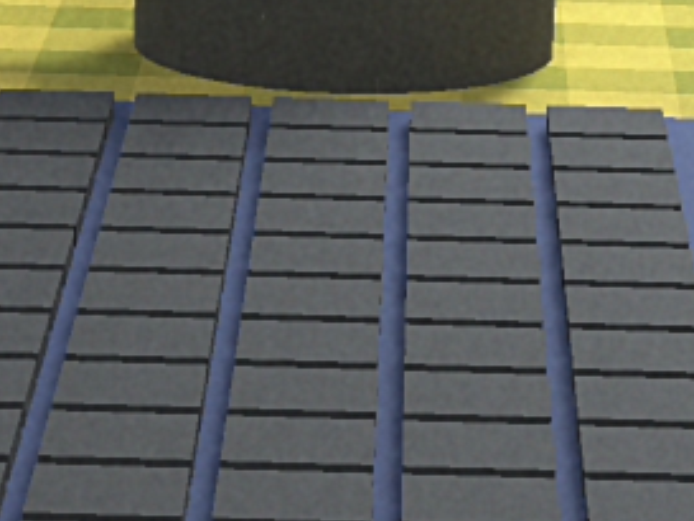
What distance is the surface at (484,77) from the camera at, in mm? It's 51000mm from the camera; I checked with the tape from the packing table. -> 51000mm can't be right. It looks like about 734mm.
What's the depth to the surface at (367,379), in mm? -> About 516mm
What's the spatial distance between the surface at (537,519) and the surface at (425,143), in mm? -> About 160mm
